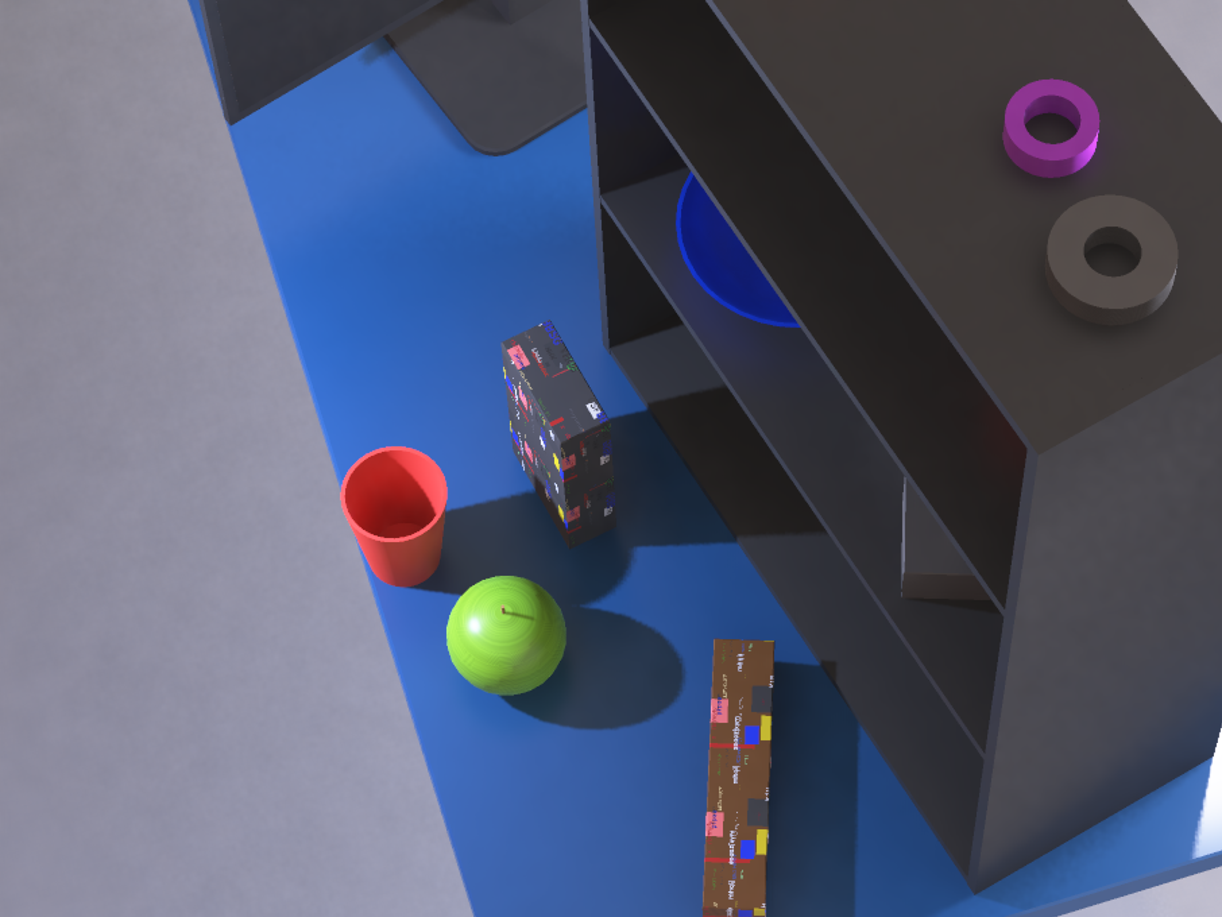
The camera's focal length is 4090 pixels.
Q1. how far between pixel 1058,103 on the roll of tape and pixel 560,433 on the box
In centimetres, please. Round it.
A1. 60 centimetres

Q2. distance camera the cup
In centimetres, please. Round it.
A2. 294 centimetres

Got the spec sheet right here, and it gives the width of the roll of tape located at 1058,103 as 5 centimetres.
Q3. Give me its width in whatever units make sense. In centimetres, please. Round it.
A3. 5 centimetres

